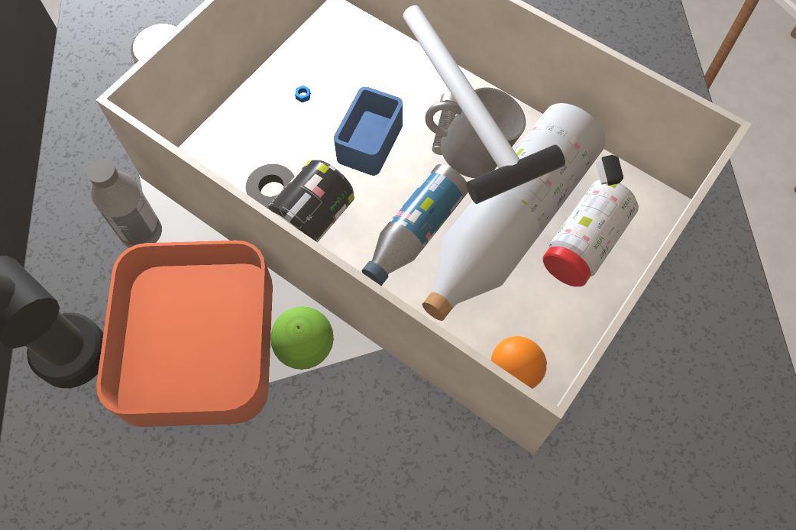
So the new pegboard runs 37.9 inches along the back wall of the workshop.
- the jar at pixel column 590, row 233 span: 5.4 inches
